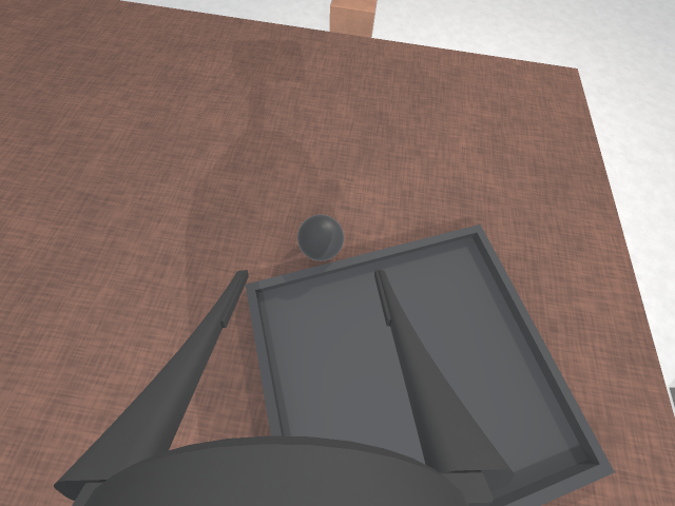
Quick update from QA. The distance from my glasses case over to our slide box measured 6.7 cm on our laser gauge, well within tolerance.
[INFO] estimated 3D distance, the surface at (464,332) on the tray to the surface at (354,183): 18.5 cm
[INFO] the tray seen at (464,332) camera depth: 23.8 cm
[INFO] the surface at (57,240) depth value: 25.7 cm
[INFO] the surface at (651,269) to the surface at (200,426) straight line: 195.4 cm
